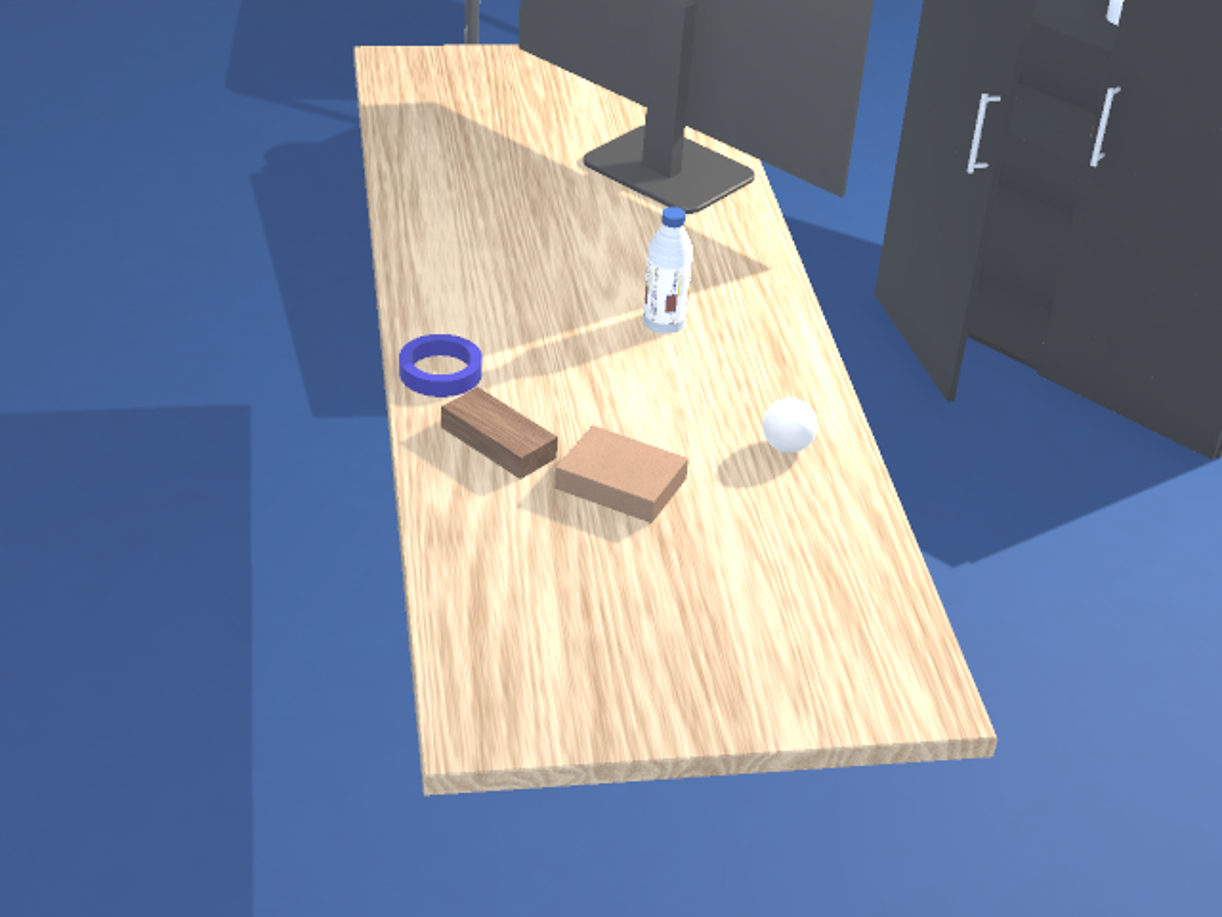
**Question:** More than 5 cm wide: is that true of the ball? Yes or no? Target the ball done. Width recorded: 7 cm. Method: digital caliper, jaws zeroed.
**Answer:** Yes

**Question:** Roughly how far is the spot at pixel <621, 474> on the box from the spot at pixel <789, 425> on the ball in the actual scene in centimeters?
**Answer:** 24

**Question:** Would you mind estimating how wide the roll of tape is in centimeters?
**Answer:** 11

